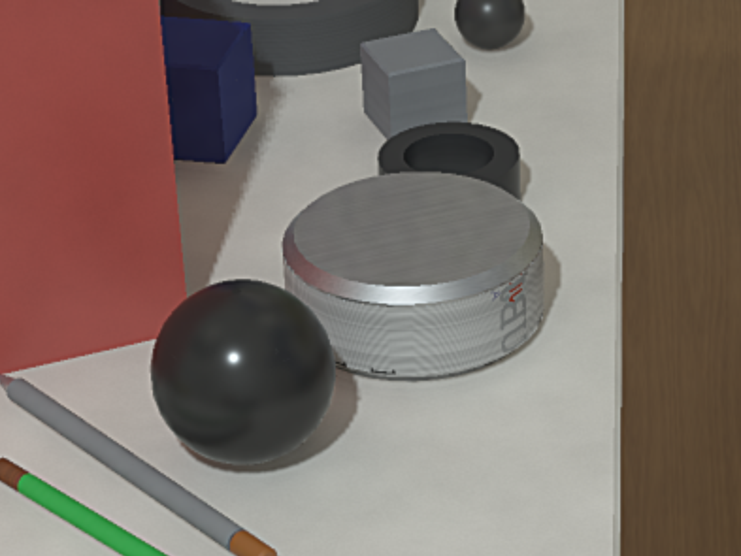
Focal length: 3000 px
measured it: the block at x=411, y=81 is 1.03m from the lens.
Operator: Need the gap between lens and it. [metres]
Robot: 1.03
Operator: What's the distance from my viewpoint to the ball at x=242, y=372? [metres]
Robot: 0.84
